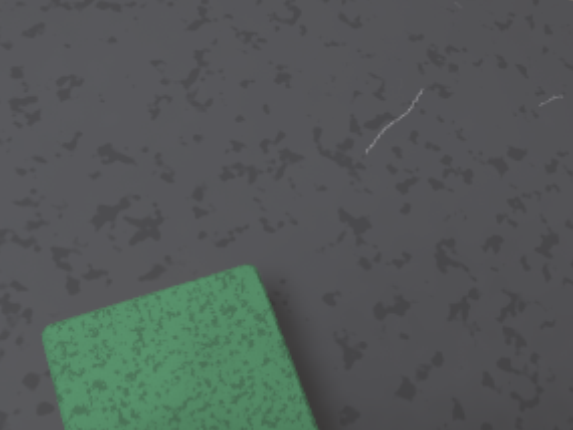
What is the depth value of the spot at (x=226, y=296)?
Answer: Approximately 22.1 cm
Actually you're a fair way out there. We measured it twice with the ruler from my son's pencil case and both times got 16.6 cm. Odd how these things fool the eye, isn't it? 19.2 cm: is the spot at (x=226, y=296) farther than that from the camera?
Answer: No
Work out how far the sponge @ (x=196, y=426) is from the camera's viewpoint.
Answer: Approximately 15.3 cm
